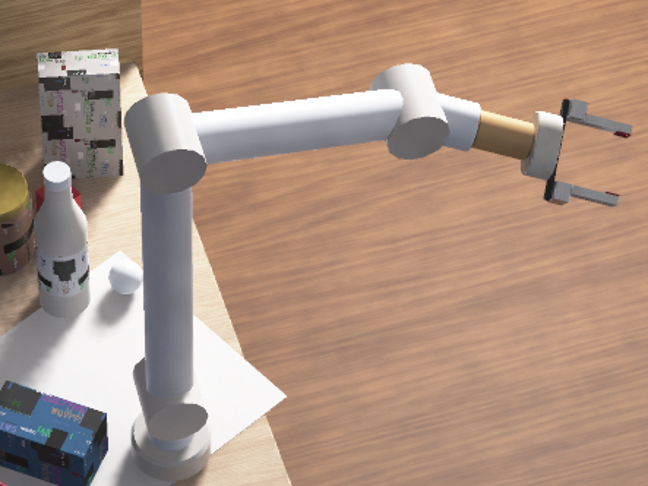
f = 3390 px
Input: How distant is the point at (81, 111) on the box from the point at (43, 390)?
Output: 1.1 feet
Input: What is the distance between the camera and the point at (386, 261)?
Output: 16.3 feet
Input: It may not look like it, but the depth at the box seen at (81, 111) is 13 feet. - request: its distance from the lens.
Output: 13 feet
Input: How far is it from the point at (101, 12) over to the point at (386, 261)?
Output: 3.3 feet
